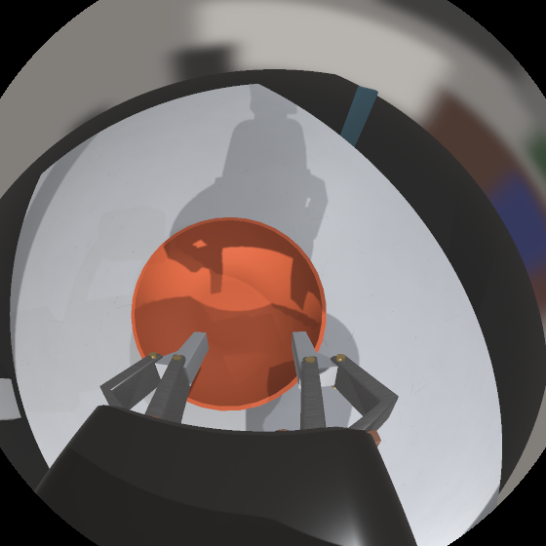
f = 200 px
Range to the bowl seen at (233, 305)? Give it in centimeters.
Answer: ~15.8 cm
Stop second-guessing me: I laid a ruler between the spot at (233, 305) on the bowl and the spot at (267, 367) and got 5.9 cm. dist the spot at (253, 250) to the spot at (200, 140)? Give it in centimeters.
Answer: ~23.3 cm
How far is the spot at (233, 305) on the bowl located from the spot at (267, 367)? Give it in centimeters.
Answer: 5.9 cm
